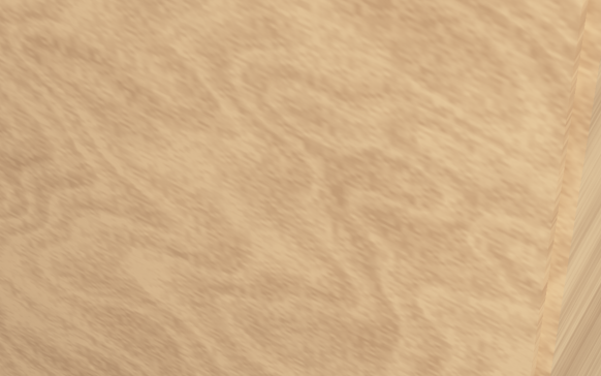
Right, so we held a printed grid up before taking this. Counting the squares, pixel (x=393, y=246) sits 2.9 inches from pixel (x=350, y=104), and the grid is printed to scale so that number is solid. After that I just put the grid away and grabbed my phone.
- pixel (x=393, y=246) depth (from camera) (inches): 30.3
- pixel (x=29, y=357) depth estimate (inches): 40.9
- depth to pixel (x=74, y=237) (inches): 35.4
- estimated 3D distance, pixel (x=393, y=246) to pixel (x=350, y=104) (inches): 2.9
